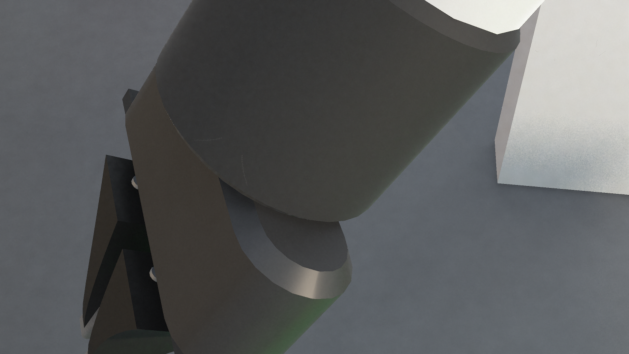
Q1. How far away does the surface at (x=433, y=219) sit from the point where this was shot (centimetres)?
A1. roughly 191cm

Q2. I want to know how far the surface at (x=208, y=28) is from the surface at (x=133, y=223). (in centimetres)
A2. roughly 8.1cm

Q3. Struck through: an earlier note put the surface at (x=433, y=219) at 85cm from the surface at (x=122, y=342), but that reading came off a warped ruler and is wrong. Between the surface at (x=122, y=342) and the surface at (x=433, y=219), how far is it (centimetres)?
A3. roughly 169.6cm

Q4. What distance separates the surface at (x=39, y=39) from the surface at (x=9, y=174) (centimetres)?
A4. roughly 56.1cm

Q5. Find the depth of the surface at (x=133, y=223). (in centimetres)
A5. roughly 24.2cm

